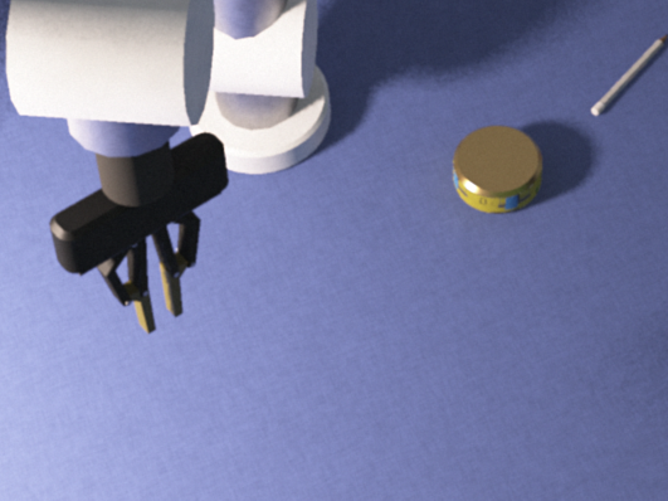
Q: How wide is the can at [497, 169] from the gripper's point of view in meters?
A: 0.08
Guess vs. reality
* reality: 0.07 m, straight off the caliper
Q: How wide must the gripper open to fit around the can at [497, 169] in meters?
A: 0.07
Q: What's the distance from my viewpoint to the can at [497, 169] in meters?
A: 1.58
